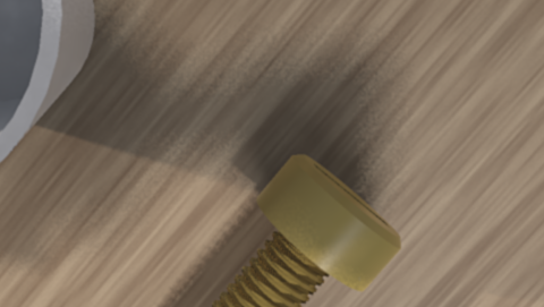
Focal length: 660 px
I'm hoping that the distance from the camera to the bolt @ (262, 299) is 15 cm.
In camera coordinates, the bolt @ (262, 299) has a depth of 17 cm.
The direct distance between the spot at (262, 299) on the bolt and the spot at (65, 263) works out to 6 cm.
